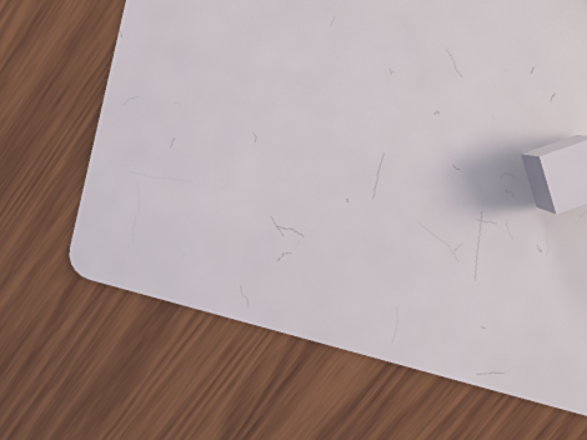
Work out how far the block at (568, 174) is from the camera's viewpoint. 278 mm.
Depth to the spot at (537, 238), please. 304 mm.
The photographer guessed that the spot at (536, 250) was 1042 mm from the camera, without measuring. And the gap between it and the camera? 305 mm.
